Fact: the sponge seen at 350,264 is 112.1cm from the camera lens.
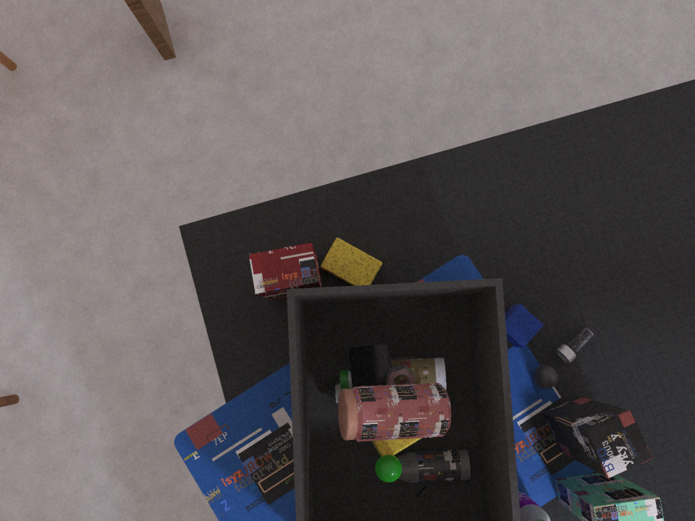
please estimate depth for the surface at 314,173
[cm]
The depth at the surface at 314,173 is 202.9cm.
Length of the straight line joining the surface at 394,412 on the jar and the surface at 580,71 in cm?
Going straight from the surface at 394,412 on the jar to the surface at 580,71 covers 155.2cm.
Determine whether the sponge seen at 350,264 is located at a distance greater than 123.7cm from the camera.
No.
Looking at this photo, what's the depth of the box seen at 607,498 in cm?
The box seen at 607,498 is at a depth of 95.8cm.
